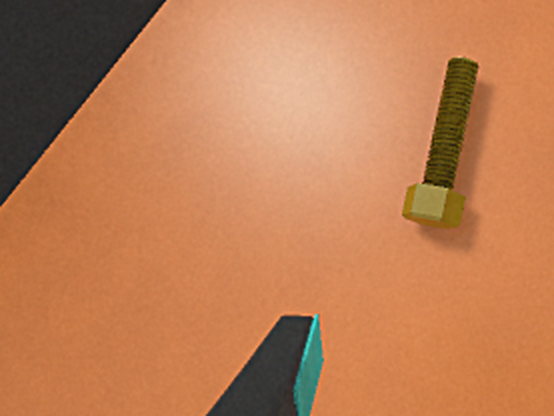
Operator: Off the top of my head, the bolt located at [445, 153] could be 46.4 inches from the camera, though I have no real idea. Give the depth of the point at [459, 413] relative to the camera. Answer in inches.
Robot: 8.1
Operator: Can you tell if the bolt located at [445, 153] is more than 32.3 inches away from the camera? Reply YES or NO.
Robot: NO
